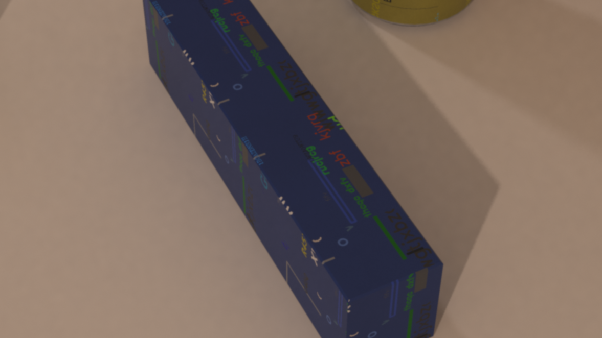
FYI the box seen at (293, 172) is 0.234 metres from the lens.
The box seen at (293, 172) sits 0.234 metres from the camera.
